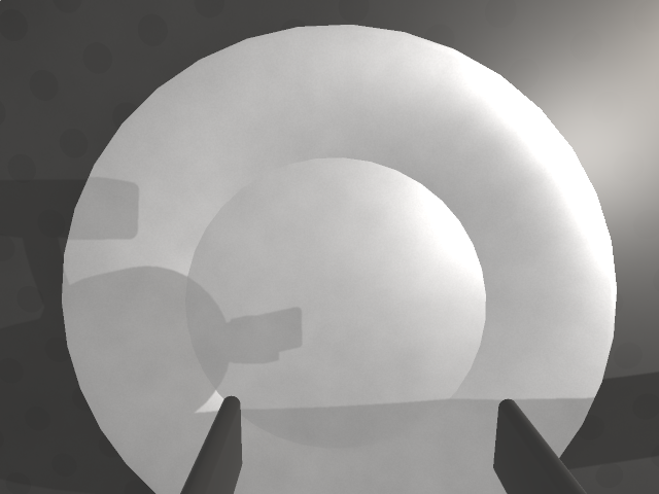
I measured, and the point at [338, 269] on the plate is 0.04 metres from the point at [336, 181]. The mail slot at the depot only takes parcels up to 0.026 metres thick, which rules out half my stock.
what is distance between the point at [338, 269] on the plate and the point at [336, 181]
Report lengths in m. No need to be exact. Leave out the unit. 0.04
